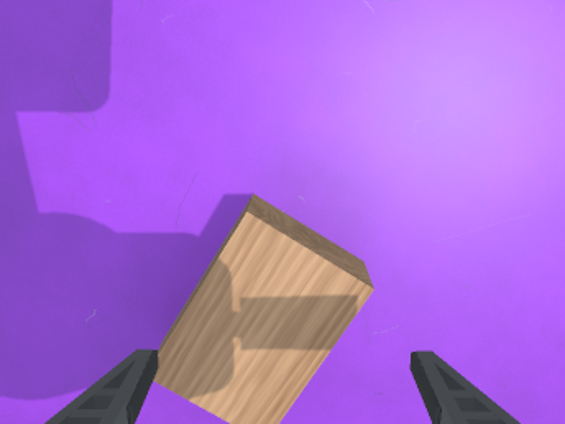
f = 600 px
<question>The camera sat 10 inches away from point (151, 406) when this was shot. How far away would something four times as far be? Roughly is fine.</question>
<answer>Going by the figure you gave, it's 40 inches.</answer>
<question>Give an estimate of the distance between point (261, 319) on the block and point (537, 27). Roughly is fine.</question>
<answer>Straight line: 6 inches.</answer>
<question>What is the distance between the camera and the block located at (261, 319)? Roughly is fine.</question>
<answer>It's 8 inches away.</answer>
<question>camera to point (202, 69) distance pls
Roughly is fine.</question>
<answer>It's 9 inches away.</answer>
